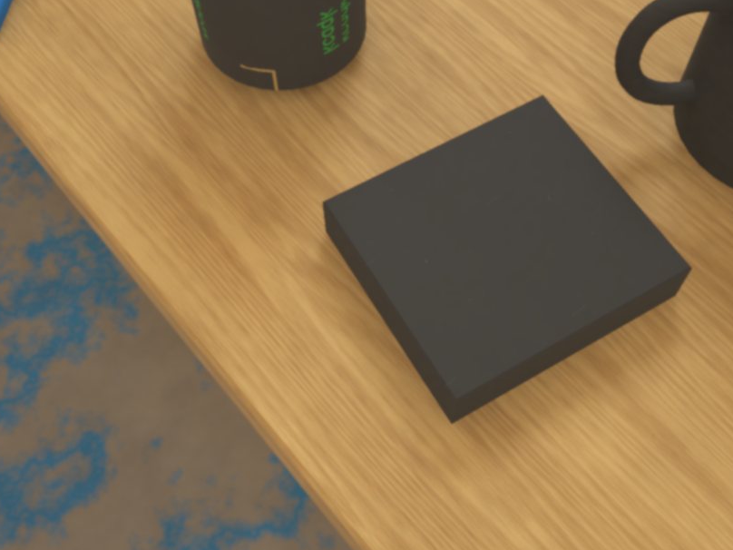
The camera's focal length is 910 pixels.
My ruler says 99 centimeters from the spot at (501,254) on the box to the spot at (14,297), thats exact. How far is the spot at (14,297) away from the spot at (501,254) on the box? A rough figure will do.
99 centimeters
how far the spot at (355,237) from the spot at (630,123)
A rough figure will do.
about 16 centimeters
